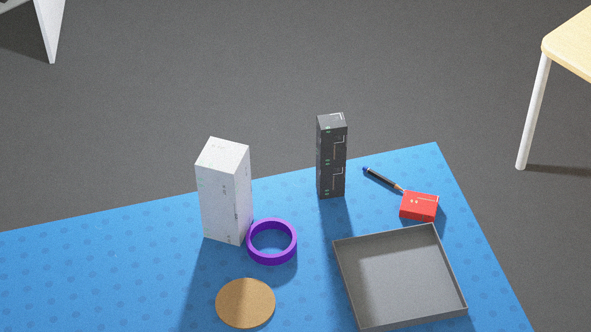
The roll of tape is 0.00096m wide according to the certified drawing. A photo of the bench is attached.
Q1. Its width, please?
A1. It looks closer to 0.09m, so I'd double-check that 0.00096m.

